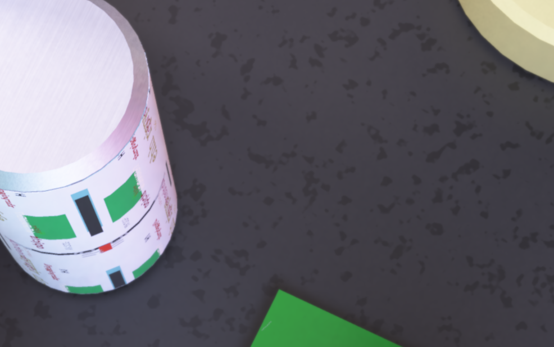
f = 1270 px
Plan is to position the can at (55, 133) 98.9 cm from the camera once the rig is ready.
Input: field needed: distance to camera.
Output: 35.8 cm
